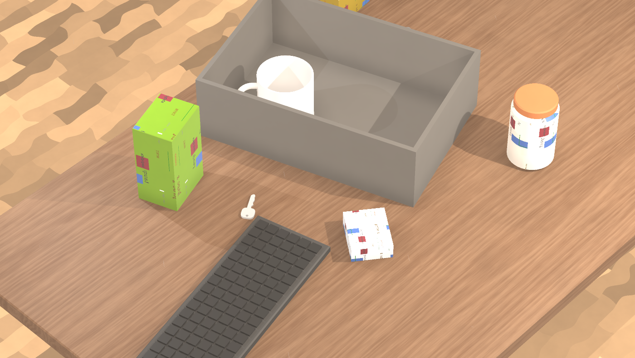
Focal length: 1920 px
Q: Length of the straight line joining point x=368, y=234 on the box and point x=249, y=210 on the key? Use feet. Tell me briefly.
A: About 0.7 feet apart.
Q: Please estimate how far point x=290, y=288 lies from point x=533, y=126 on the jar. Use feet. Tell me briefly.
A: 1.5 feet
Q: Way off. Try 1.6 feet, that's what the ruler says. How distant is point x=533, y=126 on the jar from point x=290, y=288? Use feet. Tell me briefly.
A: You said it's 1.6 feet.
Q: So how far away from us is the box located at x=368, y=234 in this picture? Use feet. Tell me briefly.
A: Depth: 10.1 feet.
